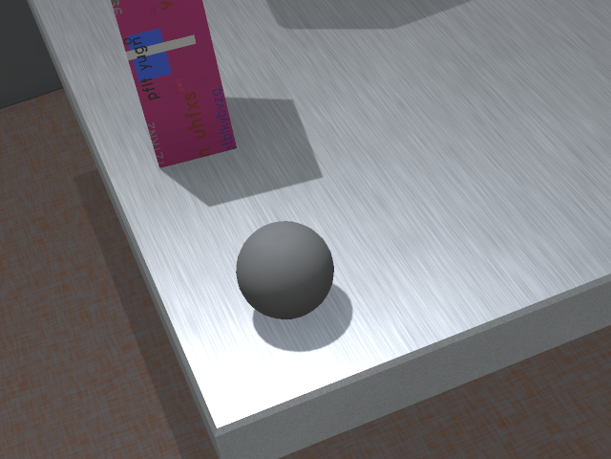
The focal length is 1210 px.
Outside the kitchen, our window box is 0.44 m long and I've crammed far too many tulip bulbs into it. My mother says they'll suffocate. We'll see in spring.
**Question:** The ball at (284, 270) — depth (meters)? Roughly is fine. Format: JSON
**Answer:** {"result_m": 0.47}

